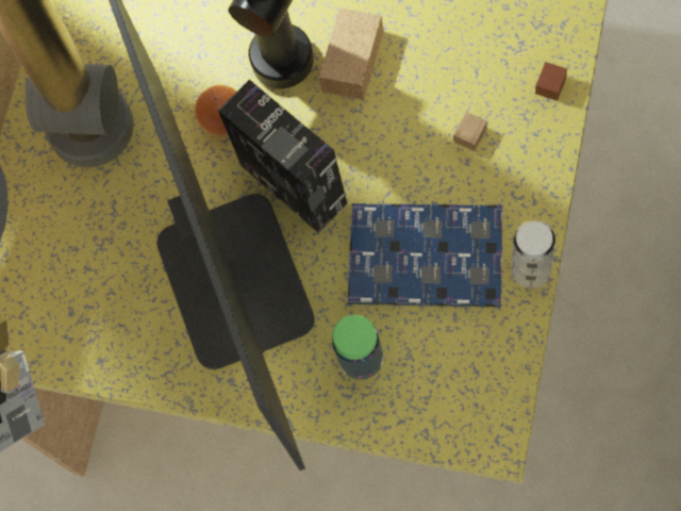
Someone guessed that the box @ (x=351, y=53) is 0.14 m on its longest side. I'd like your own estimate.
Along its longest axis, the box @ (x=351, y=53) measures 0.12 m.
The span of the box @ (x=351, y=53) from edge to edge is 0.07 m.
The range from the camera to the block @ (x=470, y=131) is 2.03 m.
